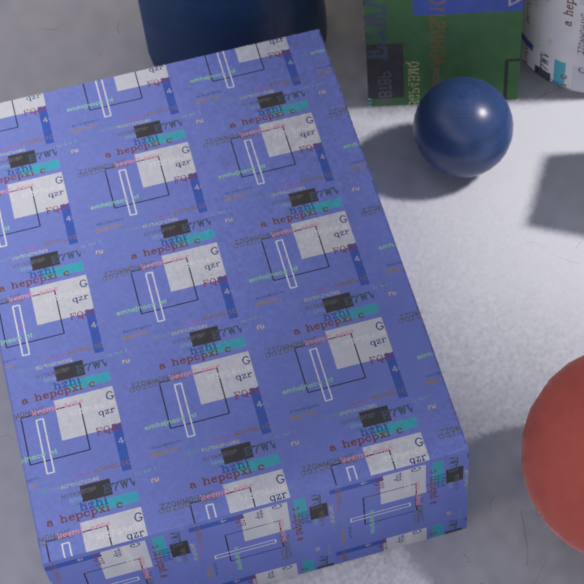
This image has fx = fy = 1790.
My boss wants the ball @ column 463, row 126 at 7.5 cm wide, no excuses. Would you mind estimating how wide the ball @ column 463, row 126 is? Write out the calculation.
Distance from the camera ~ 76.1 cm
Edge pixels: (413, 127), (513, 127)
Apparent span = 513 - 413 = 100 px
Physical span = distance from the camera * apparent span / focal length = 76.1 * 100 / 1790 = 4.3 cm
